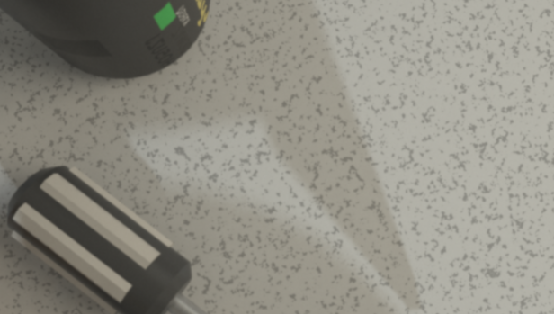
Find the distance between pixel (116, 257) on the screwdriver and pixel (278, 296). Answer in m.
0.049 m

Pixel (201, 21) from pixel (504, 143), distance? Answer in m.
0.1 m

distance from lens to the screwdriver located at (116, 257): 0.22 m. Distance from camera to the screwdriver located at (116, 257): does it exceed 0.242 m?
no

